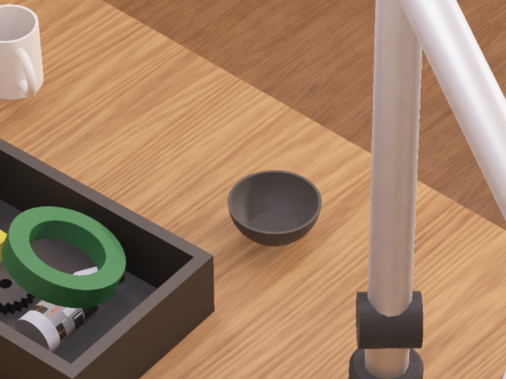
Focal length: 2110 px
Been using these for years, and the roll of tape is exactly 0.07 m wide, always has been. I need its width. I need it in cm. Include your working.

Real size = 7.0 cm (given)
Answer: 7.0 cm
